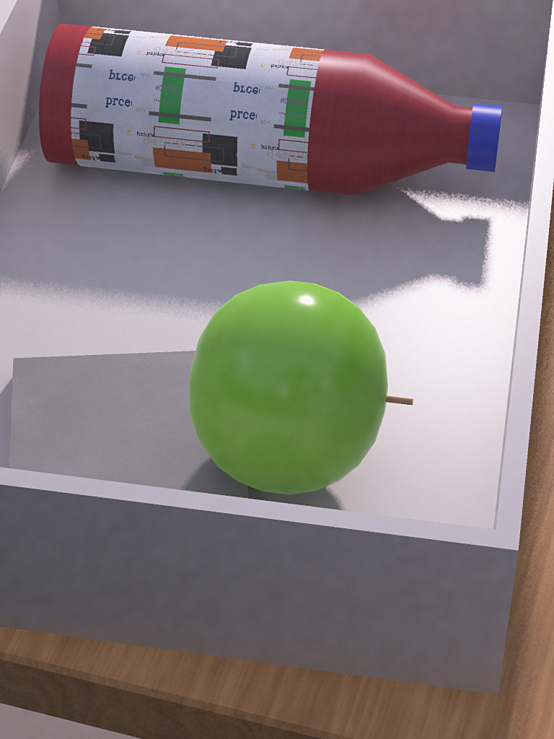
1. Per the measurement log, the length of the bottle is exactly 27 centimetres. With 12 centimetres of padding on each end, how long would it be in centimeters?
51 centimetres
